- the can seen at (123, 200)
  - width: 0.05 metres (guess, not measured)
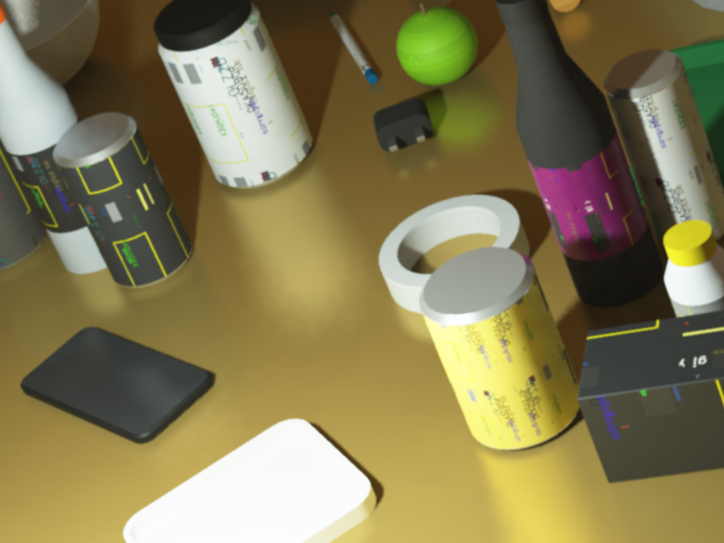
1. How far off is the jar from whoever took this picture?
Roughly 1.82 metres from the viewpoint.
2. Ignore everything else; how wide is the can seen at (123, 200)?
Around 0.06 metres across.
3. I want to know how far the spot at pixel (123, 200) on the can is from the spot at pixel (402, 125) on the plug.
Approximately 0.23 metres.
